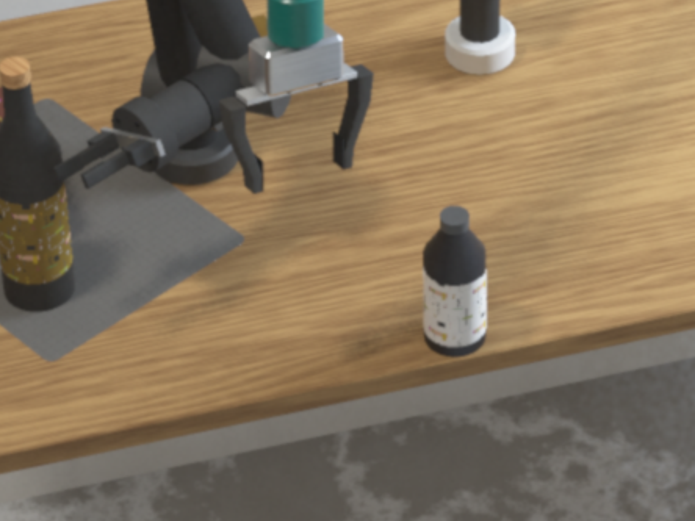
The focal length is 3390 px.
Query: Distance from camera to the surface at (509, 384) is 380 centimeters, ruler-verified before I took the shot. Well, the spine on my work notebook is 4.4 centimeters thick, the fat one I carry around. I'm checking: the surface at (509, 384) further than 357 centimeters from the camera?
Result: Yes.
